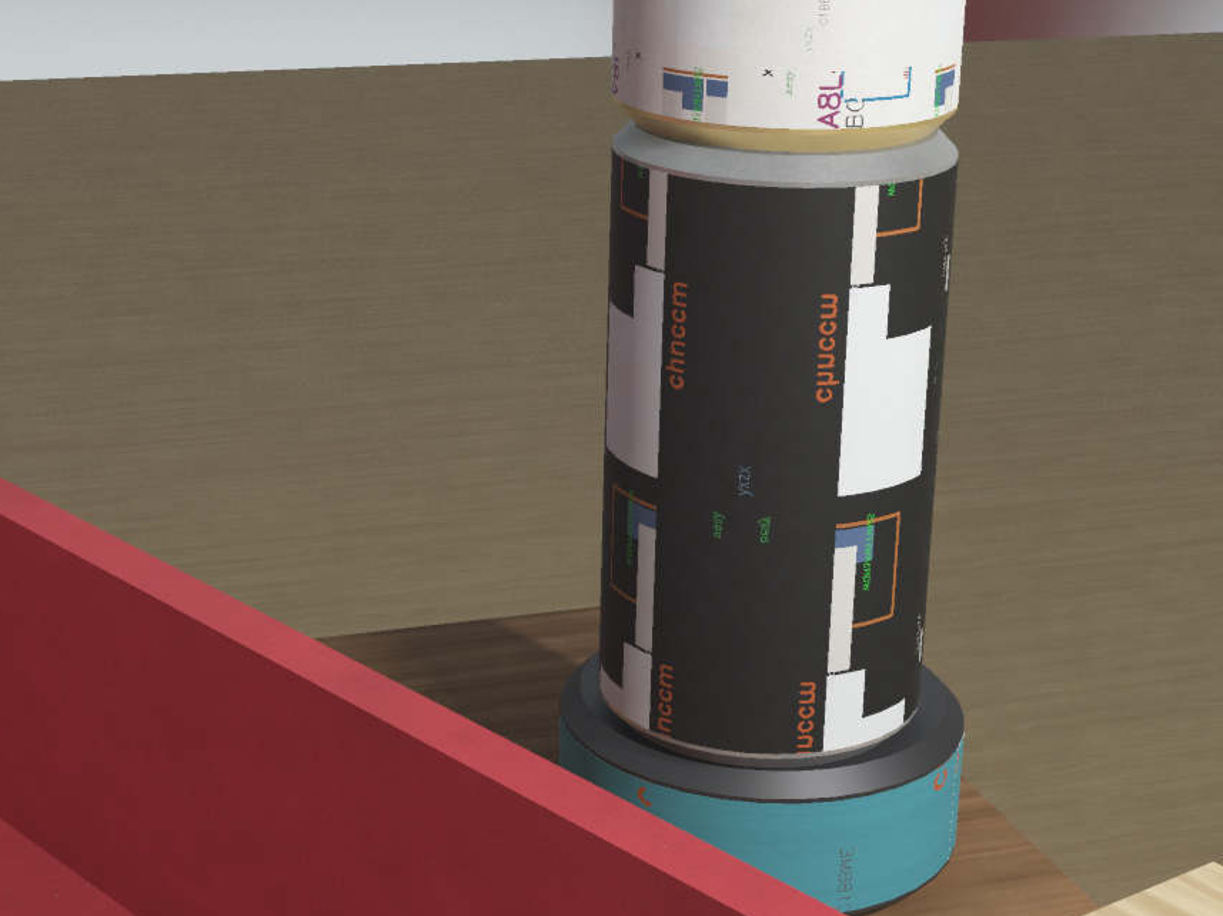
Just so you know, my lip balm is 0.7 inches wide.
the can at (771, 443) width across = 2.5 inches
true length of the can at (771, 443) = 4.7 inches
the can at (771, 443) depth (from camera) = 17.2 inches
